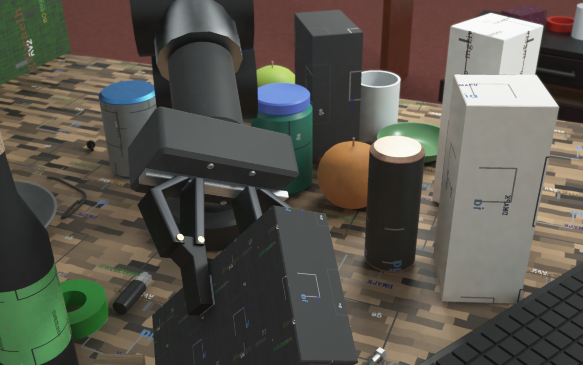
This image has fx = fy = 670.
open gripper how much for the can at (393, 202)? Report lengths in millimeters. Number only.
52
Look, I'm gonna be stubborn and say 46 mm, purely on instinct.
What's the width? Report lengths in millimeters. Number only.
52
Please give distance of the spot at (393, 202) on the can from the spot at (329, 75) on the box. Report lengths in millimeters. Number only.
254
